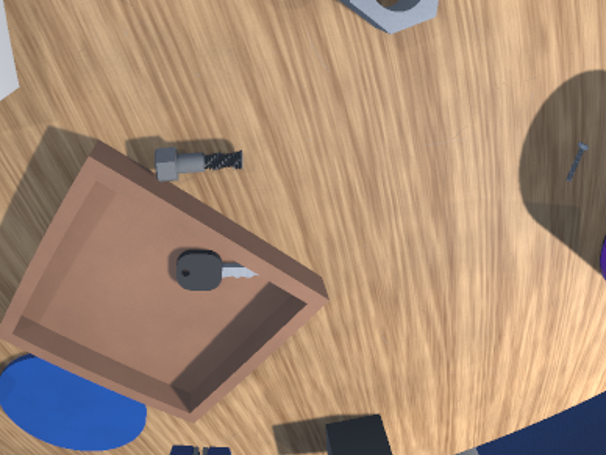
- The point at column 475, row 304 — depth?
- 25.4 centimetres.
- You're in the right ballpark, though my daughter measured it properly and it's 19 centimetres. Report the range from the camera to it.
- 19 centimetres.
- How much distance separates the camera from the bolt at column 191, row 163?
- 13 centimetres.
